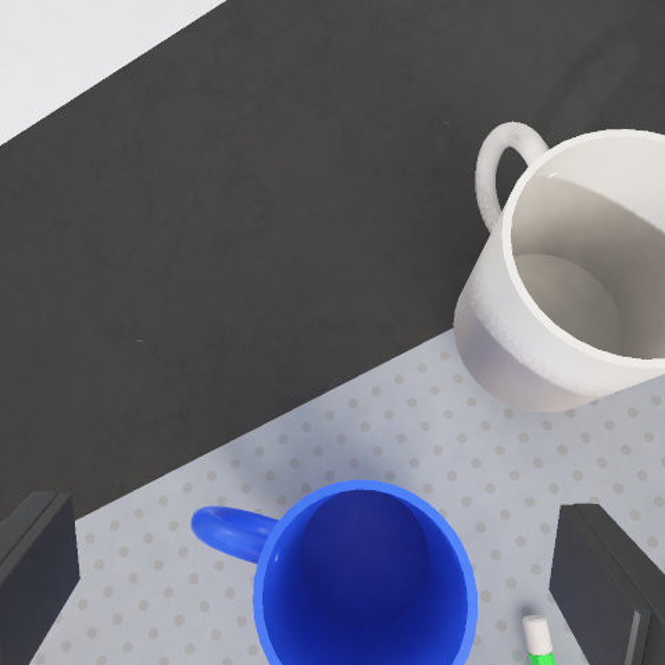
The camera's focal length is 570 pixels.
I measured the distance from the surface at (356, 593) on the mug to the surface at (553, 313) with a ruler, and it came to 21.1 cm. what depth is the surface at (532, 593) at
33.5 cm

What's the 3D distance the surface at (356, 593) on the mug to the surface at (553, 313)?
21.1 cm

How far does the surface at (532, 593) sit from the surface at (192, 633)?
19.9 cm

